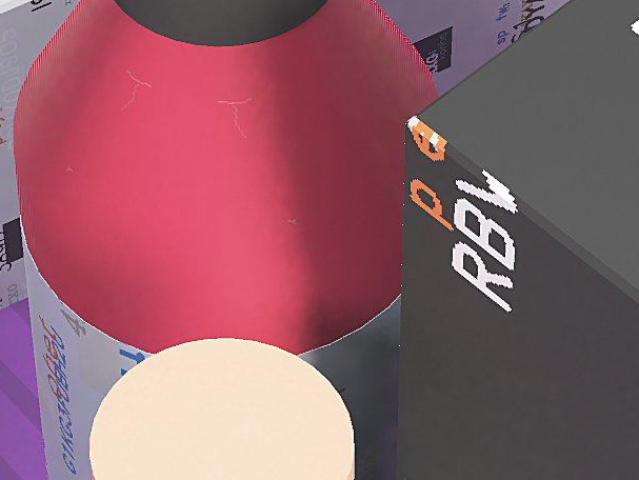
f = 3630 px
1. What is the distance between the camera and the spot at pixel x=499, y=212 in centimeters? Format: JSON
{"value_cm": 38.9}
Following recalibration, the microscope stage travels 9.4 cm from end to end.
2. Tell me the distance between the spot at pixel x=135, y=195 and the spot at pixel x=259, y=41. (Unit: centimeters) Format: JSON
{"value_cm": 2.8}
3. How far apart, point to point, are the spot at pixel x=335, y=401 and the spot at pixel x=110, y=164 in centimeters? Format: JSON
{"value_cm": 5.2}
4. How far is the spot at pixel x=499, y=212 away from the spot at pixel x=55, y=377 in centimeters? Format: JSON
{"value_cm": 11.4}
